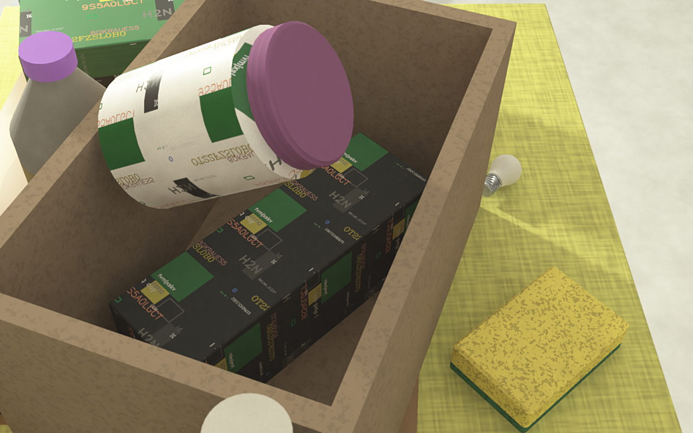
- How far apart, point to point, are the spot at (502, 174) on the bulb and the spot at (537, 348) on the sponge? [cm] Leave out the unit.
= 16
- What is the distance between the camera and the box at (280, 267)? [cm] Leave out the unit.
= 52
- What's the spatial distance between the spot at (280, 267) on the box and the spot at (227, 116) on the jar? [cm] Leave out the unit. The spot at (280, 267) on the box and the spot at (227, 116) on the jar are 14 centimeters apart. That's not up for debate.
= 14
